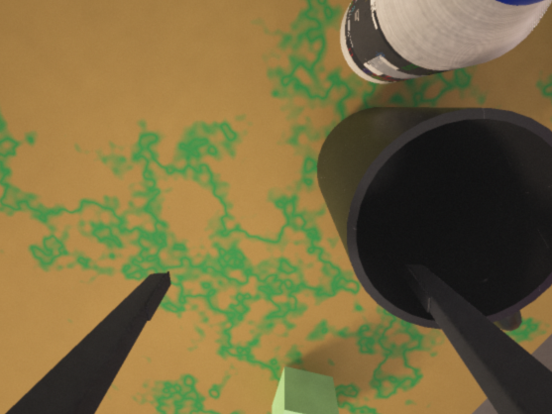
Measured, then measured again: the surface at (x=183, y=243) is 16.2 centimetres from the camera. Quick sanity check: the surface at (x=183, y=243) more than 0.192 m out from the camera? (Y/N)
N
